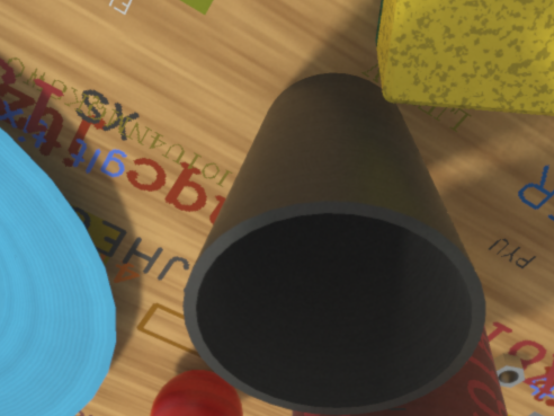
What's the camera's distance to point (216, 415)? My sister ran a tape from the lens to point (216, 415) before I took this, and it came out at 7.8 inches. 7.8 inches
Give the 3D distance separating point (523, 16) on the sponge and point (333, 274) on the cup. 2.8 inches
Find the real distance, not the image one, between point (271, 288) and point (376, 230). 1.2 inches
